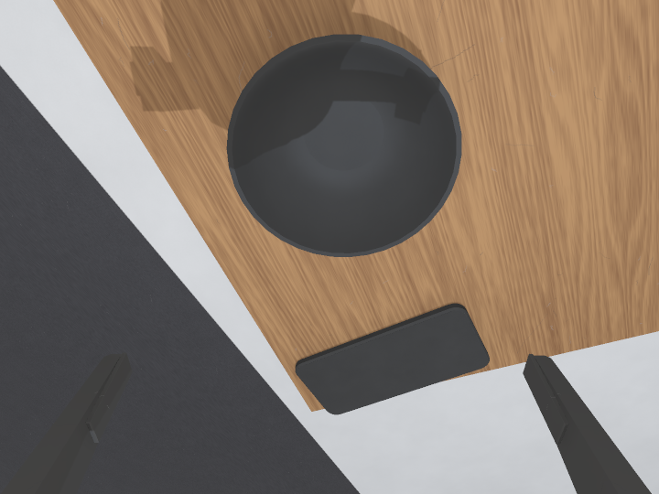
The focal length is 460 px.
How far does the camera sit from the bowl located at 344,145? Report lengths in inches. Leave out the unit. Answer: 11.9
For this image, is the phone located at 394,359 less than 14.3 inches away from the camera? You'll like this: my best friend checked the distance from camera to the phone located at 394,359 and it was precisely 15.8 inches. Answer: No
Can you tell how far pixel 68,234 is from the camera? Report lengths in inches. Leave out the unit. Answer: 56.7
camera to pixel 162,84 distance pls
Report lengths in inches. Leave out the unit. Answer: 11.3
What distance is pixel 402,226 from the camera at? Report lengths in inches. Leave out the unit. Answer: 11.4
